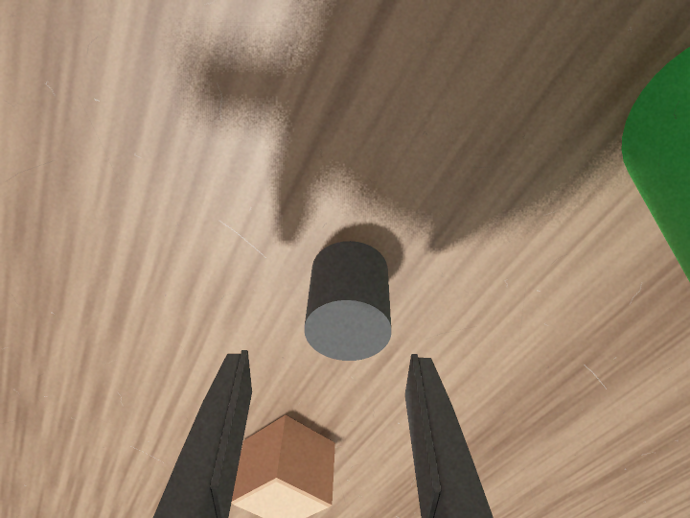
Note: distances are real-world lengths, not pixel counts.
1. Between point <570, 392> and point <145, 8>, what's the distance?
approx. 8.9 in
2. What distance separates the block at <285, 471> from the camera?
approx. 8.9 in
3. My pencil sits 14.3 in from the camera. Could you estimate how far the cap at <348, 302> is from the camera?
approx. 6.1 in
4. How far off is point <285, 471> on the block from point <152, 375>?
approx. 3 in
